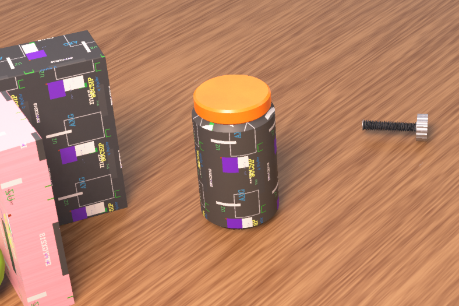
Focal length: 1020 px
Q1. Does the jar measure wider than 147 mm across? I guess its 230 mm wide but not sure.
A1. no

